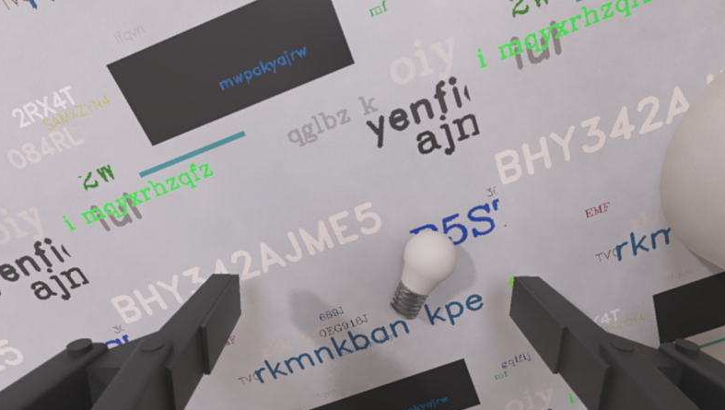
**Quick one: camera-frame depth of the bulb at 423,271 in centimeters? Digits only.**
14

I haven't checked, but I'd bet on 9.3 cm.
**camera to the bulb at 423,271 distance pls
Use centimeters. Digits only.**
14

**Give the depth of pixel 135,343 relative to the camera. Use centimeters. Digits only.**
9.1

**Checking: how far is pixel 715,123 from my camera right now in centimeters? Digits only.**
13

